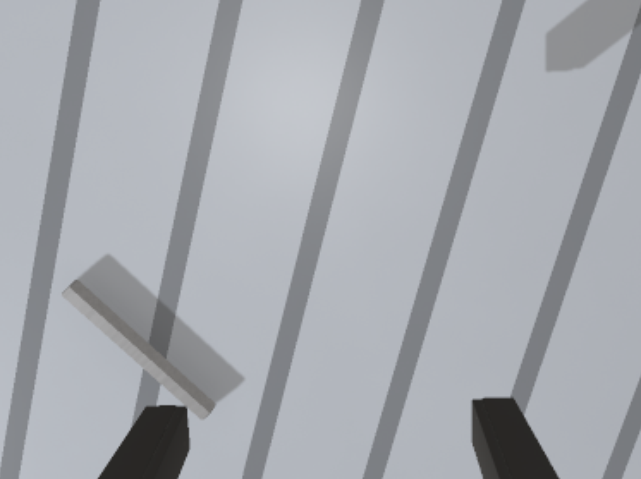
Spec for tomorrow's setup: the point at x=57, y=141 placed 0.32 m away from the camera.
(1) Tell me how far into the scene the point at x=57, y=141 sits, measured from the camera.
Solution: About 0.191 m.
